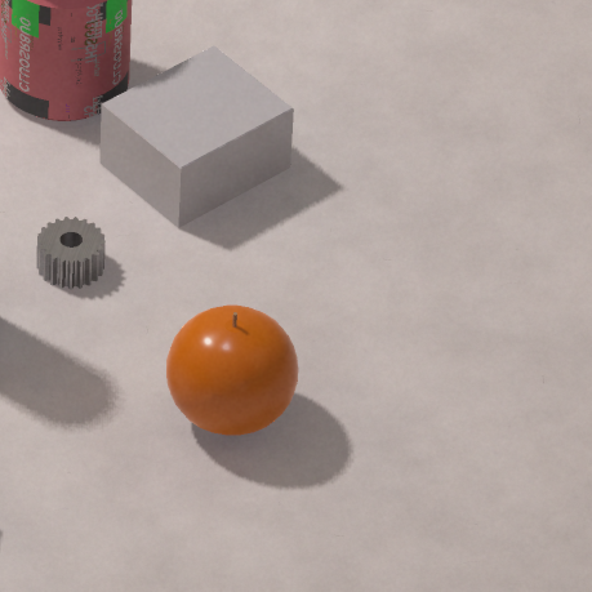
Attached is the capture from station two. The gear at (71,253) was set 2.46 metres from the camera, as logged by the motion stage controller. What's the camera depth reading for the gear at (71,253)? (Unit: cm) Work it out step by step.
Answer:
Depth = 246.0 cm (from the question)
Answer: 246.0 cm
